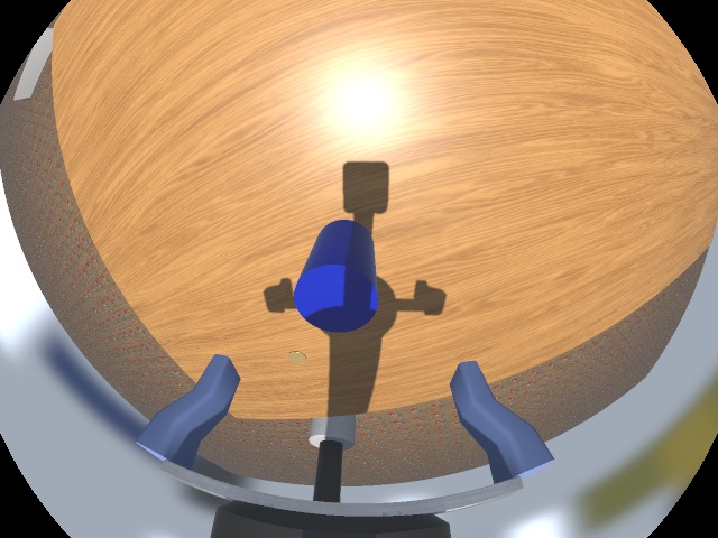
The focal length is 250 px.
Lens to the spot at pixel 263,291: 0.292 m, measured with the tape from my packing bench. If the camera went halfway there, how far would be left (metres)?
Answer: 0.146
